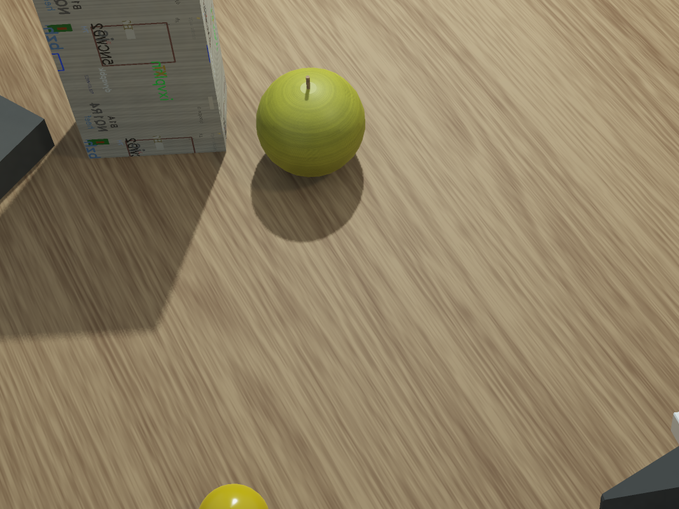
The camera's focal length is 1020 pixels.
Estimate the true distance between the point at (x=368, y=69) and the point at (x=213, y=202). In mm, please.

160 mm

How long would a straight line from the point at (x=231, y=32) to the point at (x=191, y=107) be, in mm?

128 mm

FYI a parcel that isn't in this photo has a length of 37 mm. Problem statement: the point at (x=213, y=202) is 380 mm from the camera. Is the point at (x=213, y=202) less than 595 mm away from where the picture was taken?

yes

